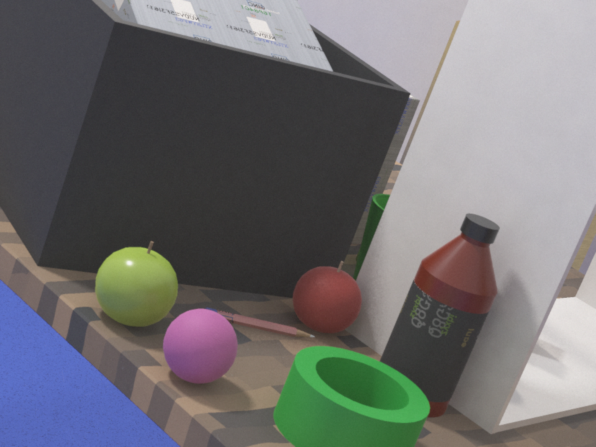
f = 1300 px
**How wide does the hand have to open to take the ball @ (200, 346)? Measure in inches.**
It's about 2.2 in across.

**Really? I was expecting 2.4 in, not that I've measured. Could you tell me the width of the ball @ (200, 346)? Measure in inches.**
That'd be about 2.2 in.

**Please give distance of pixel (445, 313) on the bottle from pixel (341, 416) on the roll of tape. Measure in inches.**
roughly 6.5 in

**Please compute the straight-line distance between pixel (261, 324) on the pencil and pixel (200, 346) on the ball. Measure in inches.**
About 6.9 in apart.

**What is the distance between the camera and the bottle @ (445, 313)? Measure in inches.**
It's about 41.6 in away.

